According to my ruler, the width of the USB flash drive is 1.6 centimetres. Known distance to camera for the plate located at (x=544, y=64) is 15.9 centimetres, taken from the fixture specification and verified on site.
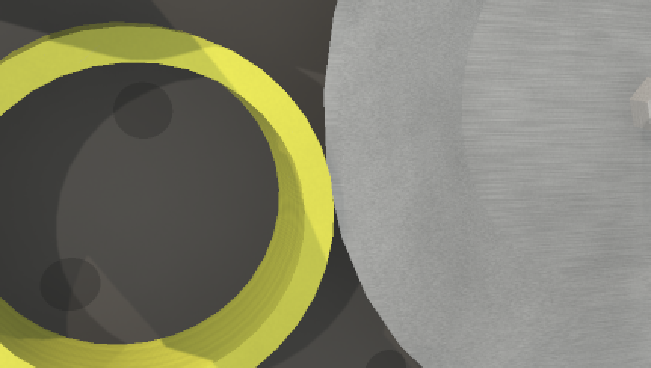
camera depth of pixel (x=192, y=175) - 14.4 centimetres
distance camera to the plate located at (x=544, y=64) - 15.9 centimetres
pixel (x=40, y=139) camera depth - 13.4 centimetres
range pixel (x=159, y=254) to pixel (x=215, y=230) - 1.1 centimetres
